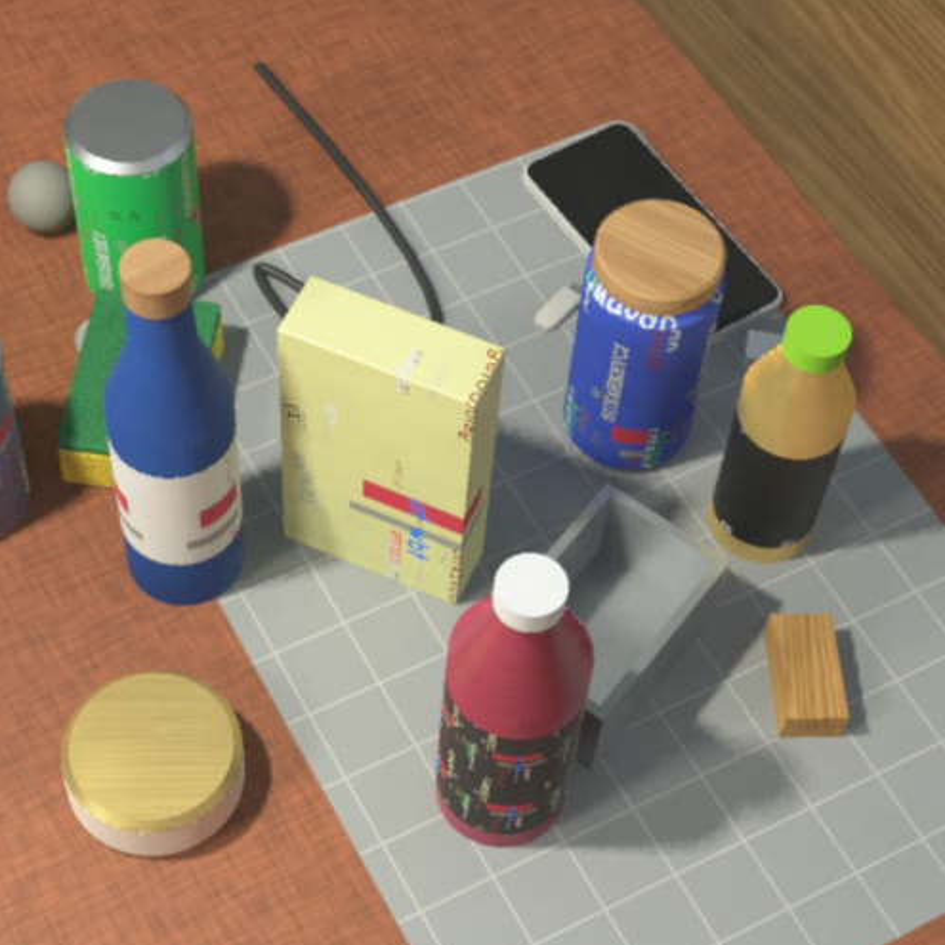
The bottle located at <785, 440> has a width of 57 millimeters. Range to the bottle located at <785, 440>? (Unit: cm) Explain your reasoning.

True size = 5.7 cm (given)
Endpoints: (734, 416), (839, 451)
Apparent size = √((839 - 734)² + (451 - 416)²) = 111 px
Focal length ≈ 2140 px
Distance from the camera = focal length · true size / apparent size = 2140 · 5.7 / 111 = 109.9 cm
